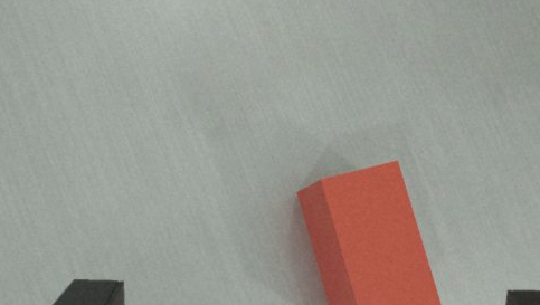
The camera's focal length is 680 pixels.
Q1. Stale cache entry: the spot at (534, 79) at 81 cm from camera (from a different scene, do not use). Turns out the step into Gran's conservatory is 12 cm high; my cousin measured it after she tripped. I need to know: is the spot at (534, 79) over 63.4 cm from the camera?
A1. nope

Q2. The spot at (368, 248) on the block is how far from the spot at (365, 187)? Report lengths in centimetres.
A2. It's about 2.1 cm.

